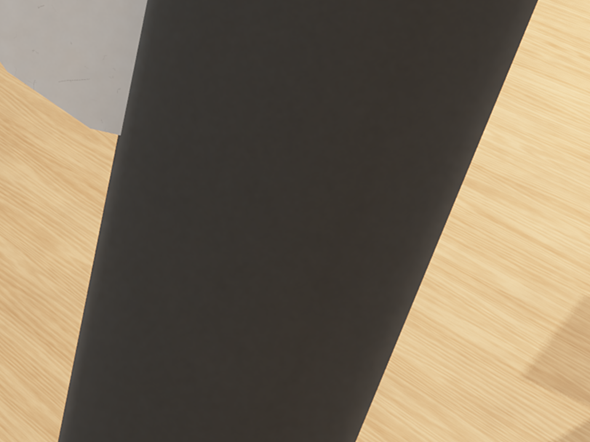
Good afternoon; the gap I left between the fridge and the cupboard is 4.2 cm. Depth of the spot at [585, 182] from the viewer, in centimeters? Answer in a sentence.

It's 91.2 cm away.

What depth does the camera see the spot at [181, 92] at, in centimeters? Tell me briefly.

About 23.4 cm from the camera.

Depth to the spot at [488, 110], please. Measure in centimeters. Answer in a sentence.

The camera is 24.3 cm from the spot at [488, 110].

